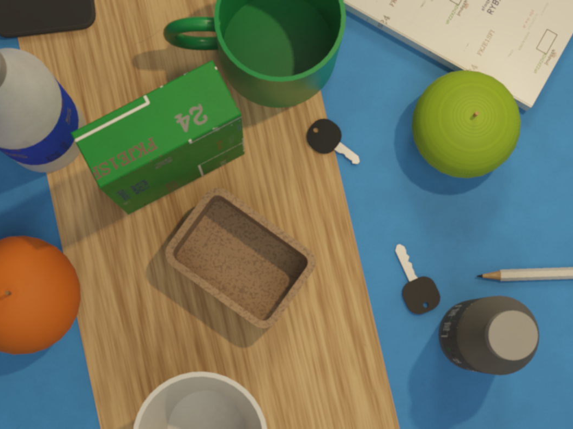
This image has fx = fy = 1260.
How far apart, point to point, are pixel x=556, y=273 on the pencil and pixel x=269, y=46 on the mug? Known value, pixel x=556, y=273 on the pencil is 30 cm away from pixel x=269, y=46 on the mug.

30 cm.

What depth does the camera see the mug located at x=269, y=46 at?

~104.1 cm.

